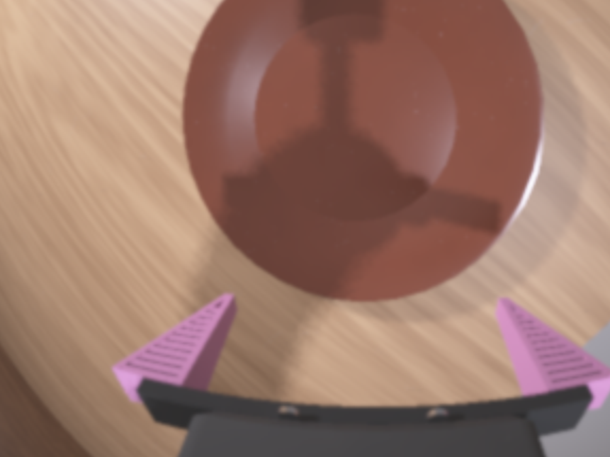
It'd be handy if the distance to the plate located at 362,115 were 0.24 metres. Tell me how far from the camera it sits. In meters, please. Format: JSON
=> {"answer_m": 0.204}
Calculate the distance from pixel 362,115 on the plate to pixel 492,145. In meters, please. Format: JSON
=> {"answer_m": 0.076}
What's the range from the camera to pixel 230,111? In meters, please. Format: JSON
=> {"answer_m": 0.23}
